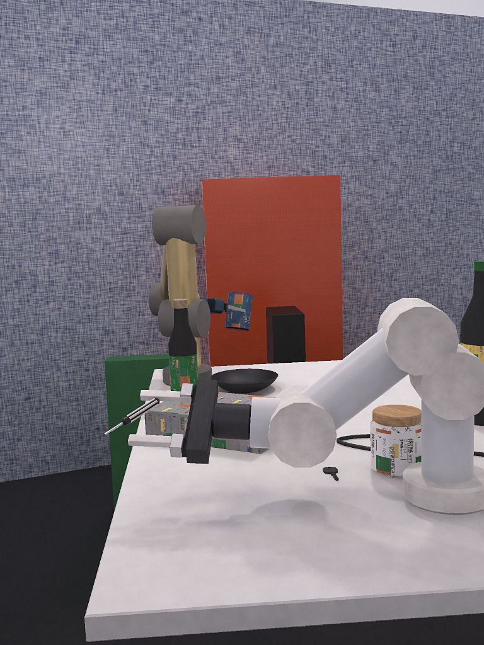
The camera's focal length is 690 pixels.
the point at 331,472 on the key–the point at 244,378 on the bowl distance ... 24.7 inches
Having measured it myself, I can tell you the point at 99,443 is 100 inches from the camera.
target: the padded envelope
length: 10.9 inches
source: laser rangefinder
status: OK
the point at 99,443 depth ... 100 inches
